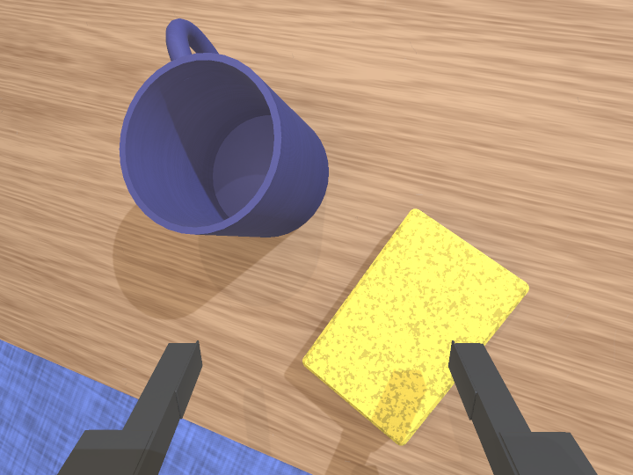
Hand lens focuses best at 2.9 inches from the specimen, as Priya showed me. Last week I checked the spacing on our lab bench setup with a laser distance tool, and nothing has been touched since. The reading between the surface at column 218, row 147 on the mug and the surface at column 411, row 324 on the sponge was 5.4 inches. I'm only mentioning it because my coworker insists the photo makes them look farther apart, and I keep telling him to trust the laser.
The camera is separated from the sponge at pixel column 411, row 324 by 7.1 inches.
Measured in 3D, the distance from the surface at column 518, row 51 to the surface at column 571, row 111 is 1.5 inches.
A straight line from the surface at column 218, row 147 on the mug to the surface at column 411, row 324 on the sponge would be 5.4 inches long.
